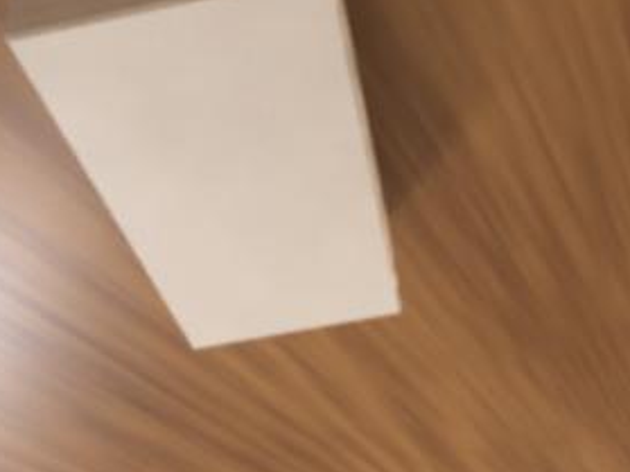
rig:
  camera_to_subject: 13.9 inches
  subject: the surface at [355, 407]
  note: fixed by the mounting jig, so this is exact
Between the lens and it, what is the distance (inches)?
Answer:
13.9
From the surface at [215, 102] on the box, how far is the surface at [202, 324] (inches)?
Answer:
3.1
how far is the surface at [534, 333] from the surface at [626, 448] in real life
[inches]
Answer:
5.2
